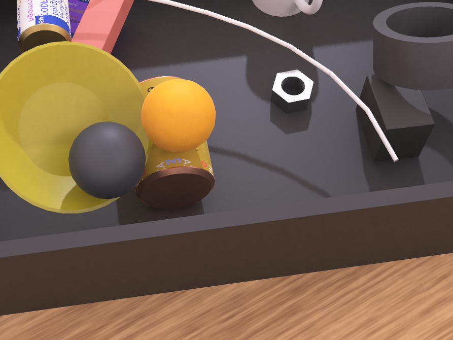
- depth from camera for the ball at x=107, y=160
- 62.7 centimetres from the camera.
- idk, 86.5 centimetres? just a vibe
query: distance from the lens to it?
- About 62.7 centimetres from the camera.
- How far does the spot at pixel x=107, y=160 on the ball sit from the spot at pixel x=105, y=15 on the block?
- It's about 21.7 centimetres.
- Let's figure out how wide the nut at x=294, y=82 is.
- That'd be about 3.8 centimetres.
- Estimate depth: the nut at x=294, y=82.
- The camera is 80.5 centimetres from the nut at x=294, y=82.
